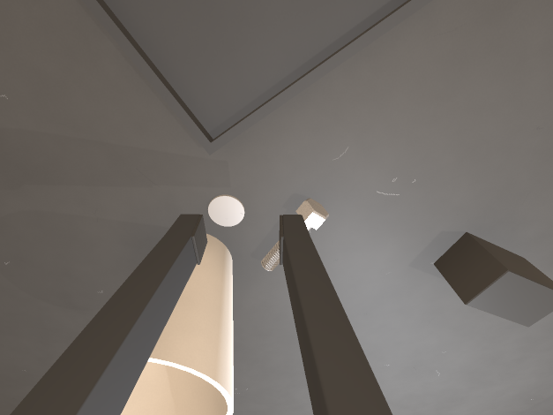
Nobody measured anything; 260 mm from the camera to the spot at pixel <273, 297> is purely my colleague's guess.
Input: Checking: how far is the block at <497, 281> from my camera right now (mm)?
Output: 167 mm or so.
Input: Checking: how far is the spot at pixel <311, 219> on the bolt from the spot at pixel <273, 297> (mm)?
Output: ~102 mm
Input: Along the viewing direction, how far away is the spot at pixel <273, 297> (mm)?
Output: That's 232 mm.
